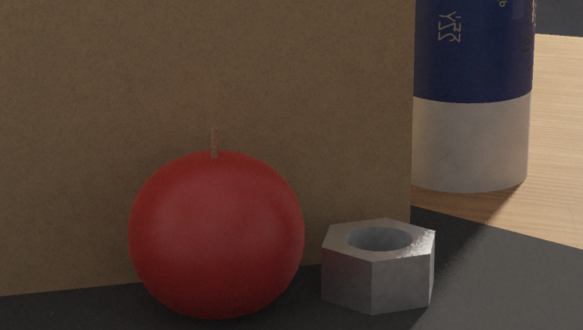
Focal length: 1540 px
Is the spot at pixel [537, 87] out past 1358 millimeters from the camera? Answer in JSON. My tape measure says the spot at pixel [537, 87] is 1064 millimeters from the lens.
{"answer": false}
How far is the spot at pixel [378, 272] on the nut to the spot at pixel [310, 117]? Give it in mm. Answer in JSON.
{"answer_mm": 87}
